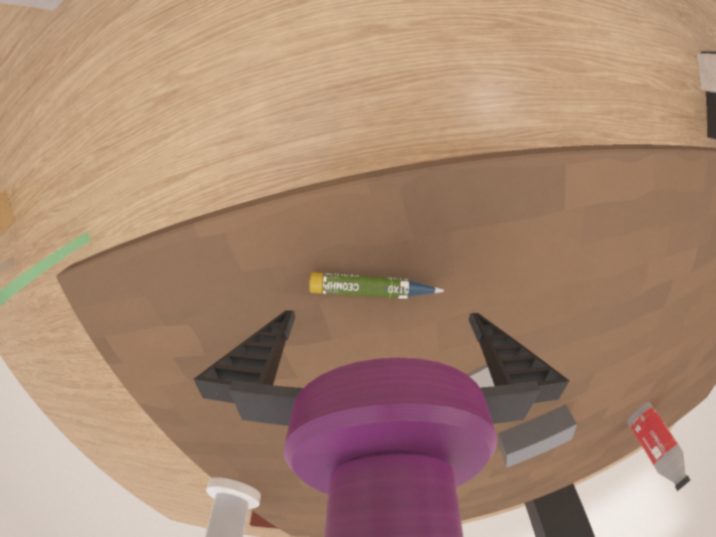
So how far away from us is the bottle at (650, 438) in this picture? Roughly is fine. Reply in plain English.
The bottle at (650, 438) sits about 29 cm away.
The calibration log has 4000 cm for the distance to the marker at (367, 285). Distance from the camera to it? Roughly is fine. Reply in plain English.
4000 cm can't be right. It looks like about 20 cm.
